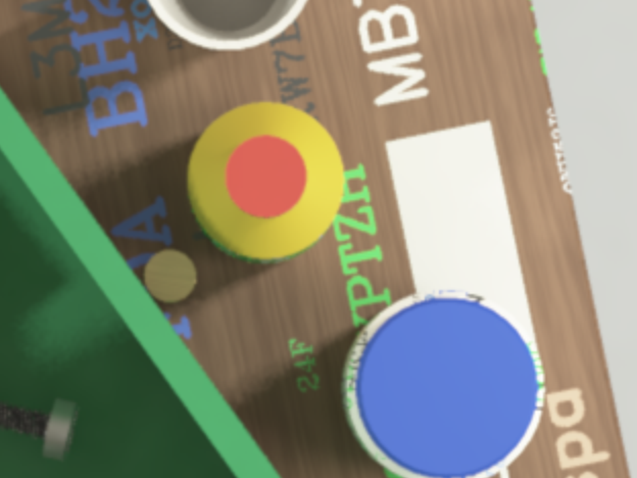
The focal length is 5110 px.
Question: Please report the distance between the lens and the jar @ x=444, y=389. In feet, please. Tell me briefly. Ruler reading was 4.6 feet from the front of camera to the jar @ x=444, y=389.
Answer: The depth is 4.6 feet.

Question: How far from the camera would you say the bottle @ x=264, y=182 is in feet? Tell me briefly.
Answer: It's 4.6 feet away.

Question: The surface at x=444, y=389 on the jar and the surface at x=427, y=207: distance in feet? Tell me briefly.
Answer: I get 0.3 feet.

